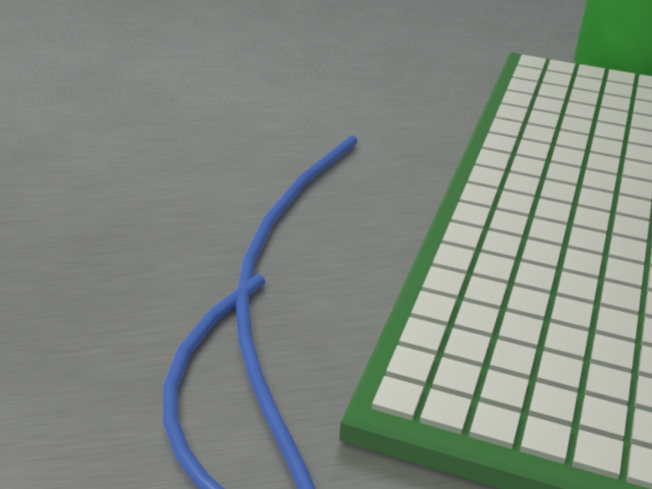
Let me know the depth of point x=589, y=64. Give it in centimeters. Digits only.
61.5

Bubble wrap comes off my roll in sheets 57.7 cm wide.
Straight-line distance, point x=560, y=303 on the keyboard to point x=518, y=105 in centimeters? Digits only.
18.5

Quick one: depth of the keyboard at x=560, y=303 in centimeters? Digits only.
39.6

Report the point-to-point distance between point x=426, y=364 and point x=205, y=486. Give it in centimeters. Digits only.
10.1

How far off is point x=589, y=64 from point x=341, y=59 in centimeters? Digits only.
16.9

